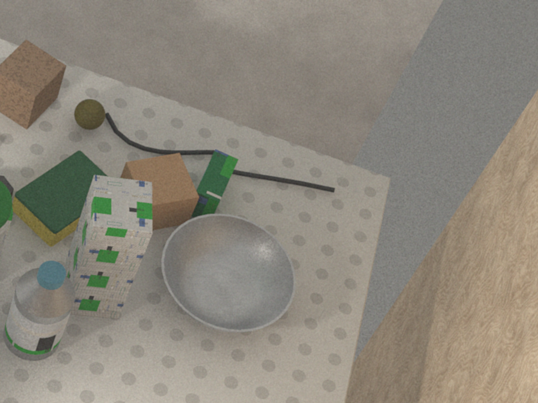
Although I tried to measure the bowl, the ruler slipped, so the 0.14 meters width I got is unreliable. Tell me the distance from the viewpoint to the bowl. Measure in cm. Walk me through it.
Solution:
Actual span ≈ 16.9 cm
Opposite edges: (164, 248), (292, 299)
Apparent span = √((292 - 164)² + (299 - 248)²) = 138 px
Focal length ≈ 1520 px
Distance = focal length × actual span / apparent span = 1520 × 16.9 / 138 = 186.1 cm
